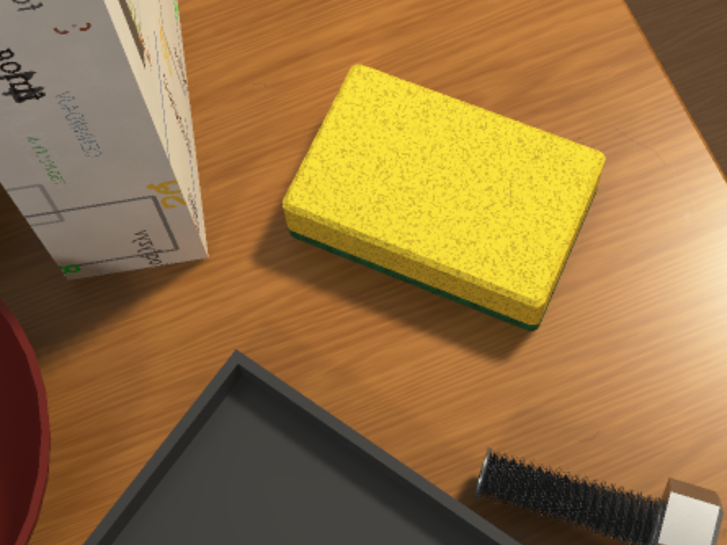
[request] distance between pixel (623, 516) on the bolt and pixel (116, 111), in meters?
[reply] 0.216m
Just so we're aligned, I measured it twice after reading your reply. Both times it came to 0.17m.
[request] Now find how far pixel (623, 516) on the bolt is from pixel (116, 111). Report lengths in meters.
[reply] 0.17m
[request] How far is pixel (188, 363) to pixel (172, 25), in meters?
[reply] 0.106m
